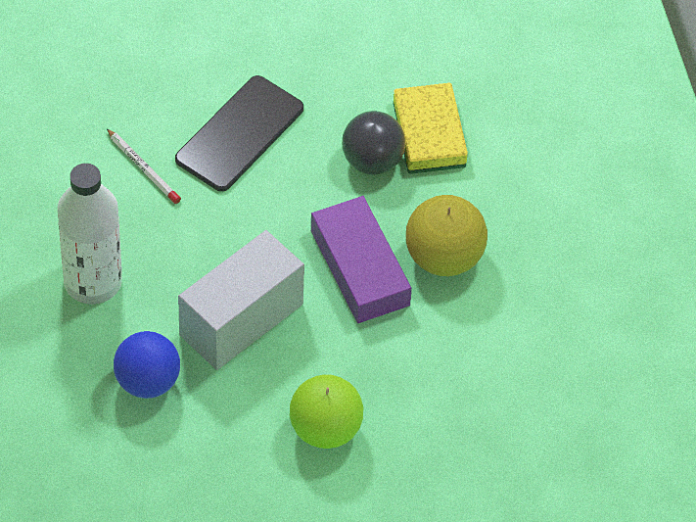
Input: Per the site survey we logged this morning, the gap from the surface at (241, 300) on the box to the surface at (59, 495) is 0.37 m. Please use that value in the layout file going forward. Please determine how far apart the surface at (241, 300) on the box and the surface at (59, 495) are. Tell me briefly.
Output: According to the information above, 0.37 m.
